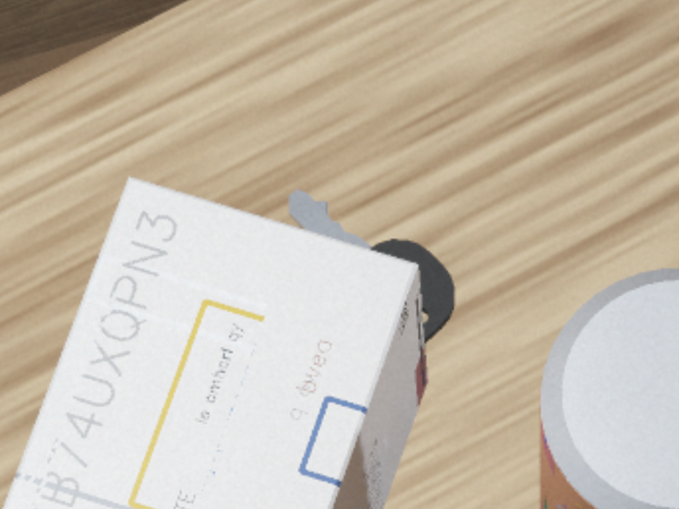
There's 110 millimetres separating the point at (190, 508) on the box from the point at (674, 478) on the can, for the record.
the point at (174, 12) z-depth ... 936 millimetres
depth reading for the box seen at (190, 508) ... 815 millimetres
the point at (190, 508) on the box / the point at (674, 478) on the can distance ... 110 millimetres
